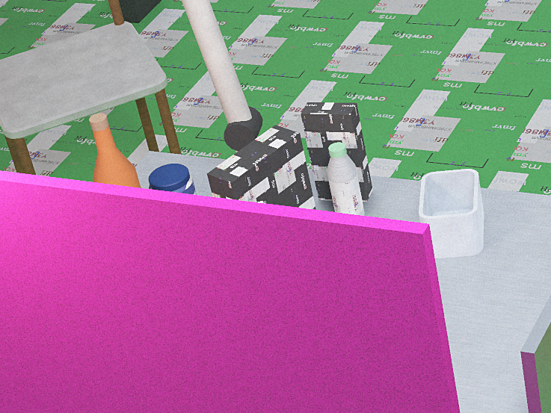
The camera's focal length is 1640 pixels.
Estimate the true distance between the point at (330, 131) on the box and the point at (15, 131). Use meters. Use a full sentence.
As the crow flies, the point at (330, 131) on the box to the point at (15, 131) is 1.47 m.
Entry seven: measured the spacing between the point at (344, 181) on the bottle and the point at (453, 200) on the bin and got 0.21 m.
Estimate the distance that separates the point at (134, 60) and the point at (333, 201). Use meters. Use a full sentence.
The point at (134, 60) and the point at (333, 201) are 1.69 m apart.
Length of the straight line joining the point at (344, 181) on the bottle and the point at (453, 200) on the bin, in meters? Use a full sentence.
The point at (344, 181) on the bottle and the point at (453, 200) on the bin are 0.21 m apart.
